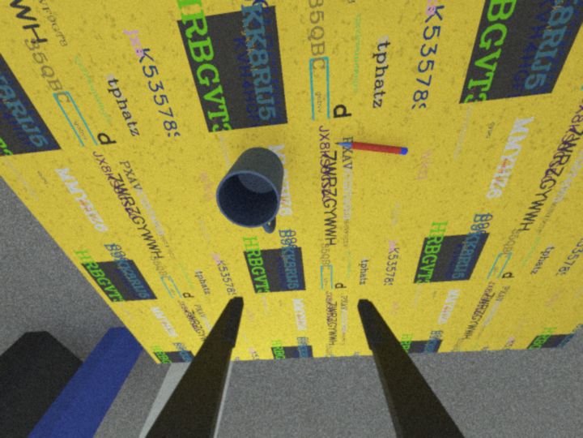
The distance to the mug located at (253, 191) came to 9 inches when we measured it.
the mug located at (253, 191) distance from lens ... 9 inches
